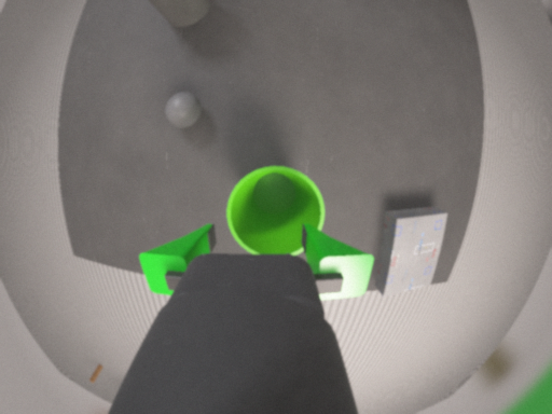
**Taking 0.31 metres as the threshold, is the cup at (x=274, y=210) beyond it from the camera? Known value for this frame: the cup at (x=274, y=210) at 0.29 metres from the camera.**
No

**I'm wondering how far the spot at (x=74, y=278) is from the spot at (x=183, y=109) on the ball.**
Approximately 2 metres

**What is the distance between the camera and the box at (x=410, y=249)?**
Approximately 0.28 metres

